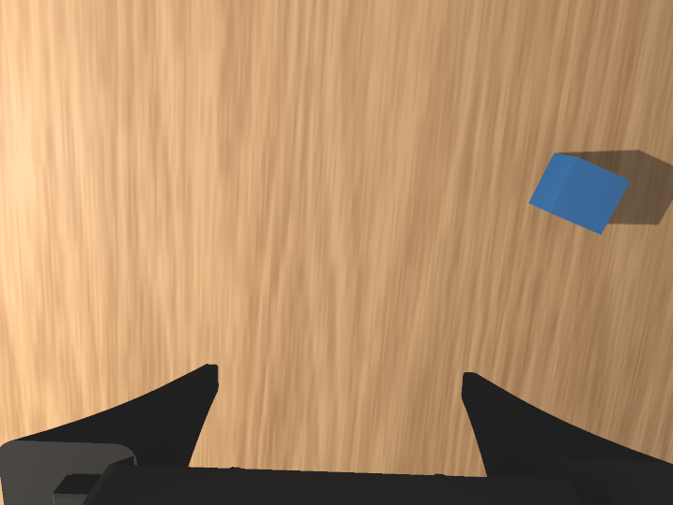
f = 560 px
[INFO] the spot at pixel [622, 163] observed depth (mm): 322
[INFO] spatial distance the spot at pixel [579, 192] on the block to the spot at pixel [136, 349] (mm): 268
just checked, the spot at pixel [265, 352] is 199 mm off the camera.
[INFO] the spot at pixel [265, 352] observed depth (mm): 199
